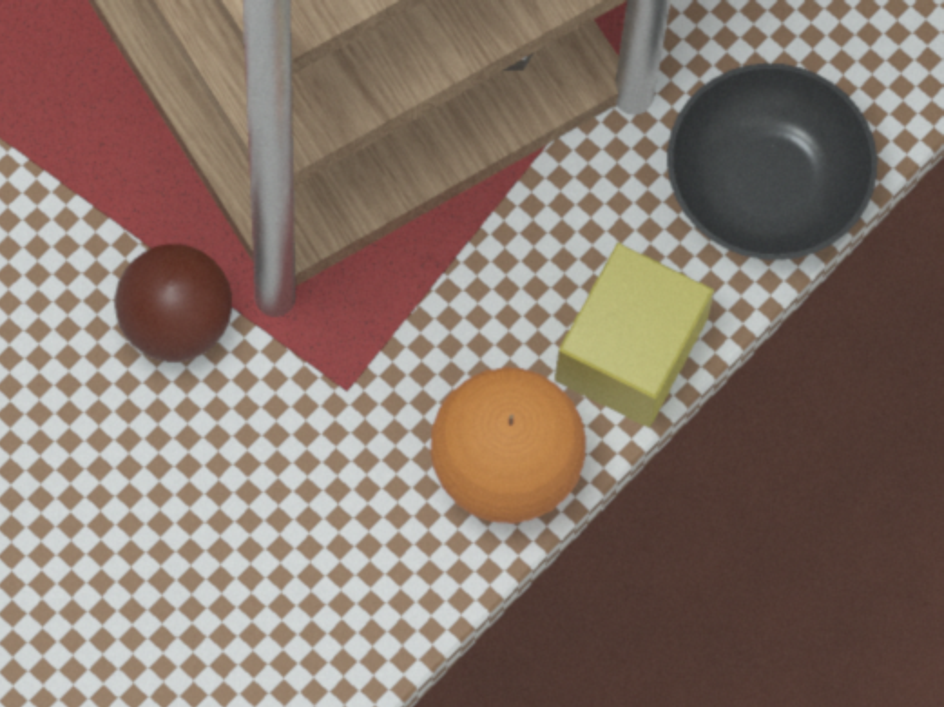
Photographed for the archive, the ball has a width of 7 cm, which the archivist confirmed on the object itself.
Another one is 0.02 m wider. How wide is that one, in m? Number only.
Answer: 0.09
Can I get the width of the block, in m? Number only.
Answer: 0.07
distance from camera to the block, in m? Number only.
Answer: 2.94
